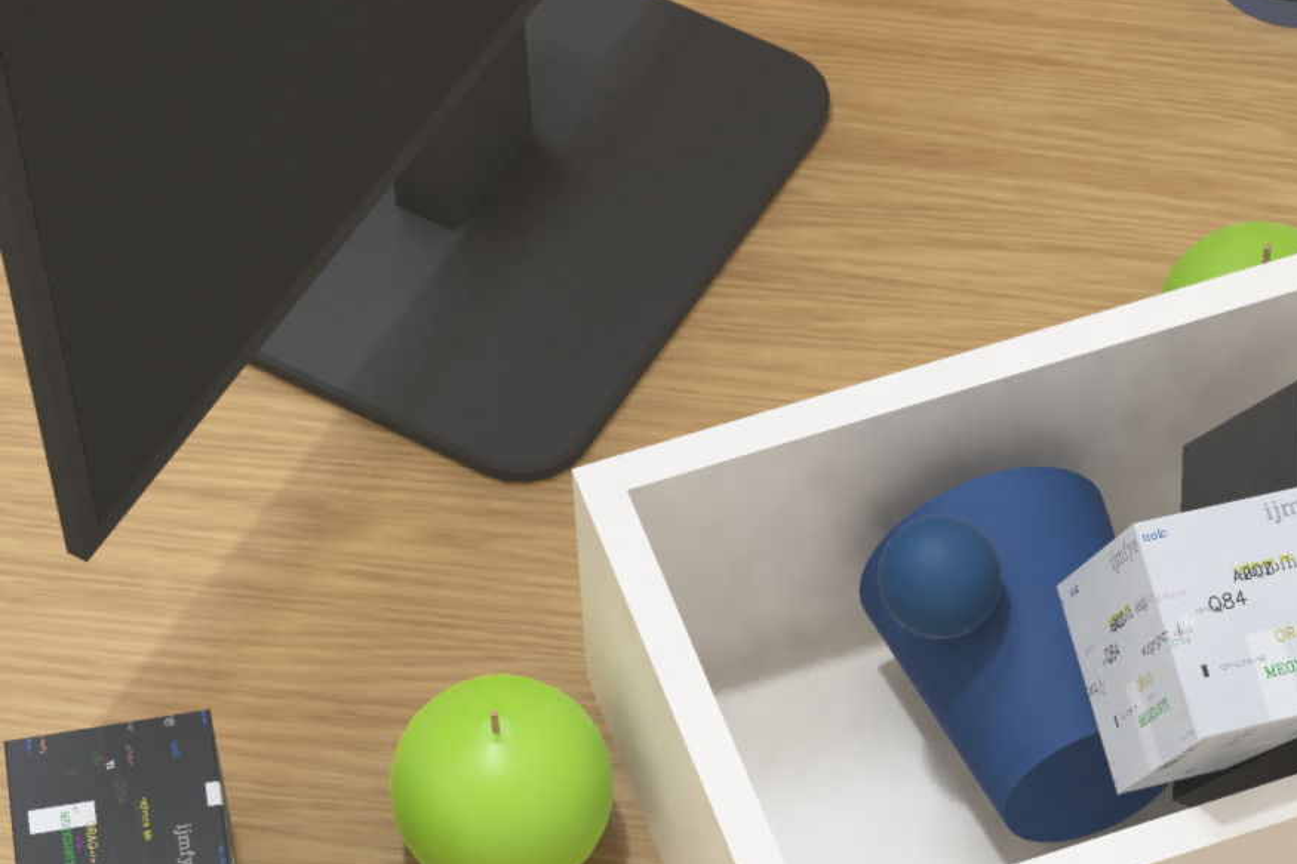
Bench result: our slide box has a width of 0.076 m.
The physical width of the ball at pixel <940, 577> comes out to 0.04 m.
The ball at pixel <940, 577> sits 1.5 m from the camera.
